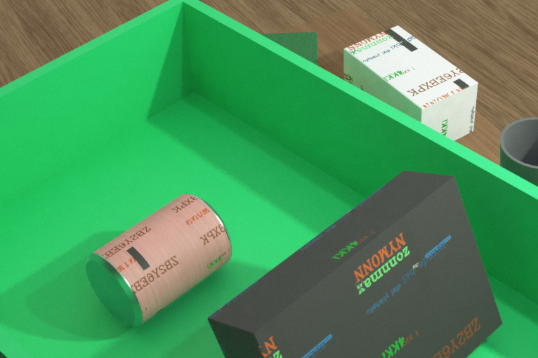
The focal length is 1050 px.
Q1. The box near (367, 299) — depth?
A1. 77.7 cm

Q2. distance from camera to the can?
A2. 88.5 cm

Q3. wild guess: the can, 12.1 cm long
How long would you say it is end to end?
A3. 12.5 cm

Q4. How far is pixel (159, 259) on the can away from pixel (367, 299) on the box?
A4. 20.4 cm

